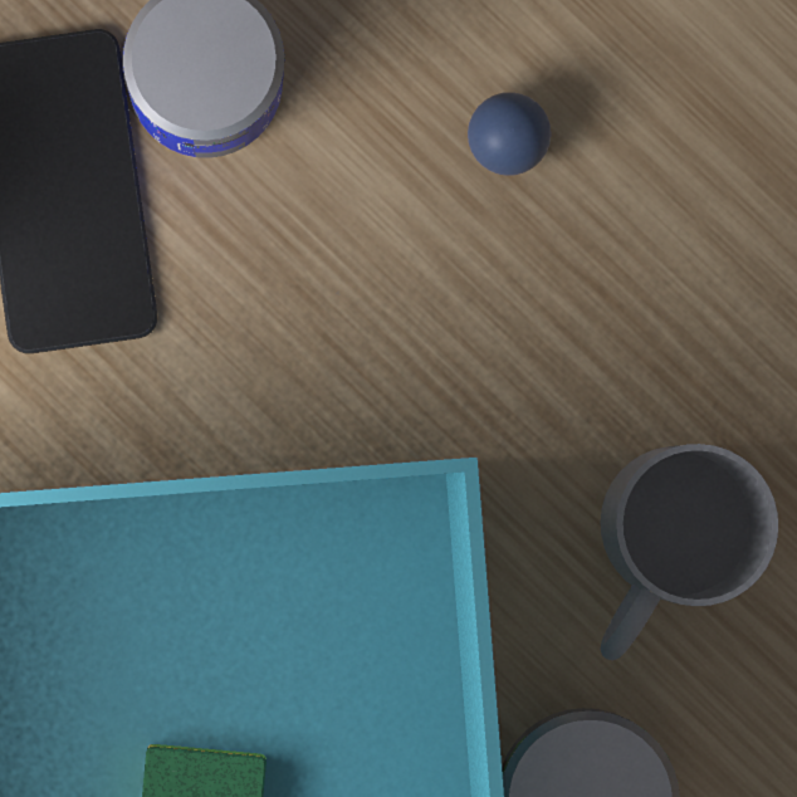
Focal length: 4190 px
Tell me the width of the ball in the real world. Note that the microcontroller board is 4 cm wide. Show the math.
Distance from the camera ≈ 199.0 cm
Edge pixels: (468, 133), (549, 133)
Size in pixels = 549 - 468 = 81 px
Real size = distance from the camera · size in pixels / focal length = 199.0 · 81 / 4190 = 3.8 cm
